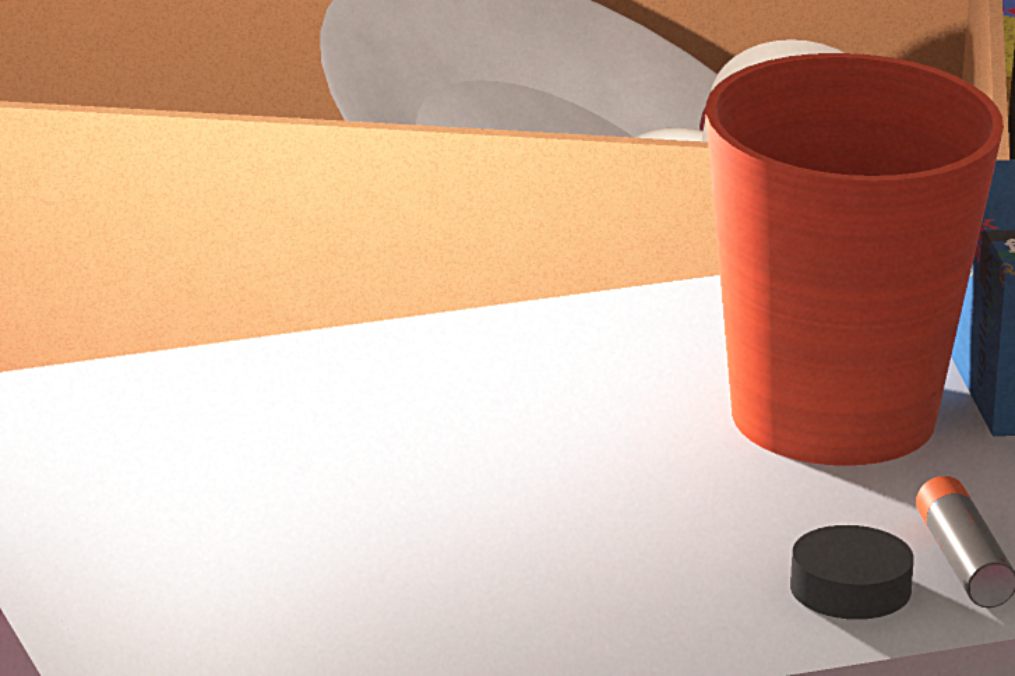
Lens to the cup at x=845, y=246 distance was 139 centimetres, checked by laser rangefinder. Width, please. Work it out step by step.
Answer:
Distance from the camera ≈ 139.0 cm (as stated)
Opposite edges: (720, 269), (974, 247)
Apparent size = √((974 - 720)² + (269 - 247)²) = 255 px
Focal length ≈ 6340 px
Real size = distance from the camera · apparent size / focal length = 139.0 · 255 / 6340 = 5.6 cm
